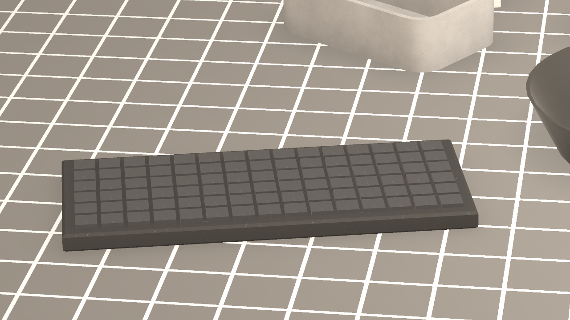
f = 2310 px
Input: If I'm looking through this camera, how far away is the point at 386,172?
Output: 173 cm
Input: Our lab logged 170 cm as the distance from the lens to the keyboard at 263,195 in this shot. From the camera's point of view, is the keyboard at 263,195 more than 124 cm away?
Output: Yes
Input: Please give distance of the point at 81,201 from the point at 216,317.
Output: 18 cm
